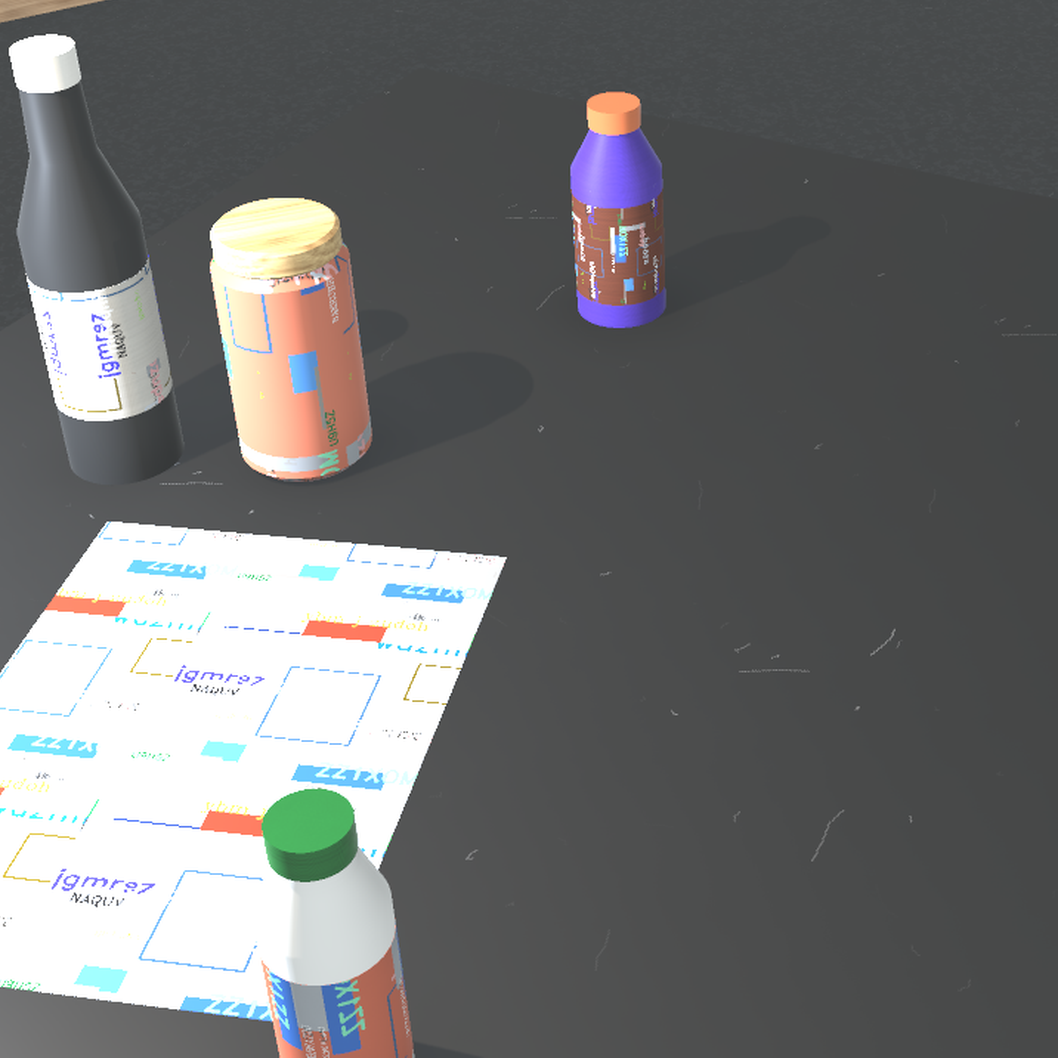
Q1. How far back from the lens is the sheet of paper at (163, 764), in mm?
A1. About 866 millimeters

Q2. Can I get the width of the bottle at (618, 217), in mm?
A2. About 52 millimeters

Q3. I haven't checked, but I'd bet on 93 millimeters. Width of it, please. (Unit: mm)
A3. About 52 millimeters

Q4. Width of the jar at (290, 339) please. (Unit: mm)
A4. About 67 millimeters

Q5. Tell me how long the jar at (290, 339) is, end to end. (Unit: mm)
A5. About 145 millimeters

